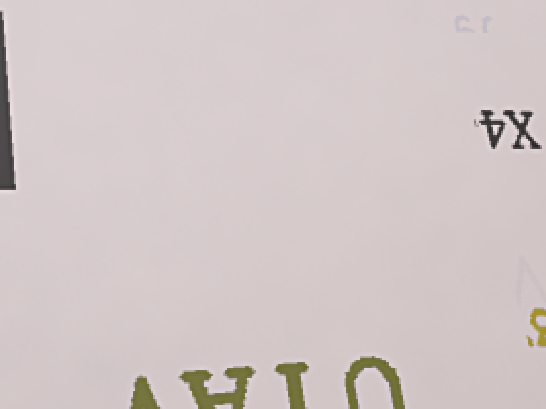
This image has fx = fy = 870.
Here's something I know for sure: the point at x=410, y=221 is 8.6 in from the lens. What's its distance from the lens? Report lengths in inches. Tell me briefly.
8.6 in, as you mentioned.
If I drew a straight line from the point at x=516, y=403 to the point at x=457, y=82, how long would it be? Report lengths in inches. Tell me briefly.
Straight line: 3.2 in.
